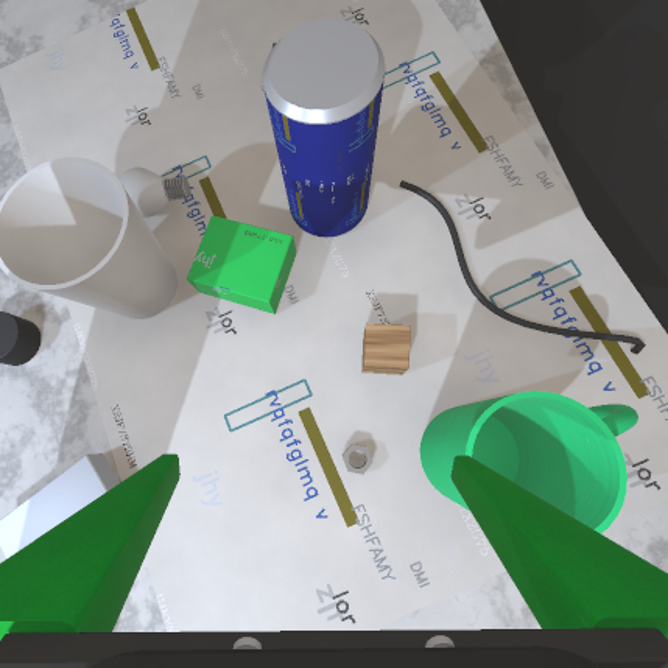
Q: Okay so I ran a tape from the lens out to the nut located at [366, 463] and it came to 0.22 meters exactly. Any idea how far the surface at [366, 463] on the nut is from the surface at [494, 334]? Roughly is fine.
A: 0.12 meters
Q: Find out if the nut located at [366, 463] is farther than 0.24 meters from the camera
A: no
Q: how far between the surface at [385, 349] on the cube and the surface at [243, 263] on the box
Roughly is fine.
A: Straight line: 0.11 meters.
